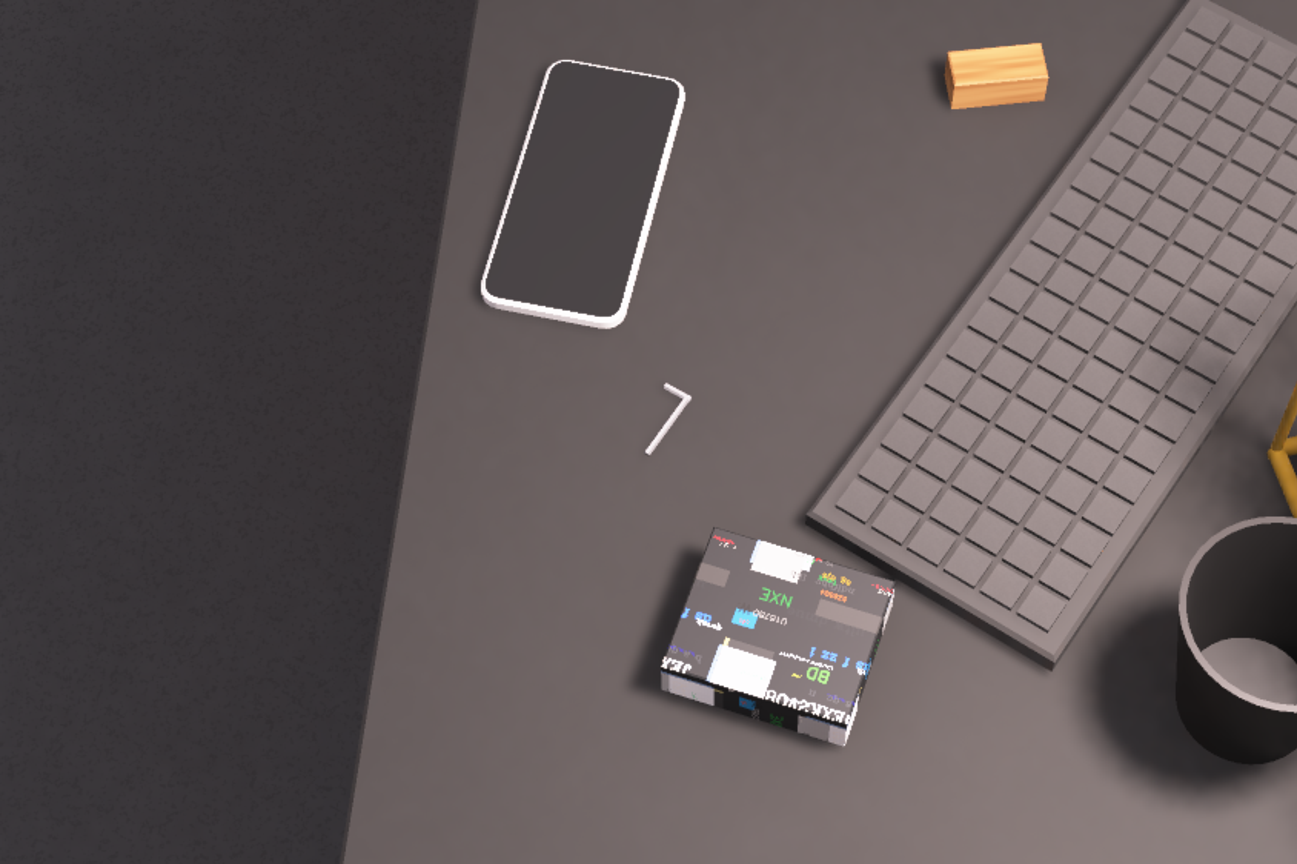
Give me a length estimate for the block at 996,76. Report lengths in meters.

0.049 m

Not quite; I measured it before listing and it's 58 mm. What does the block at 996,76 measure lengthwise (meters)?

0.058 m

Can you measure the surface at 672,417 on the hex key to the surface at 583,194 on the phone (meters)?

0.151 m

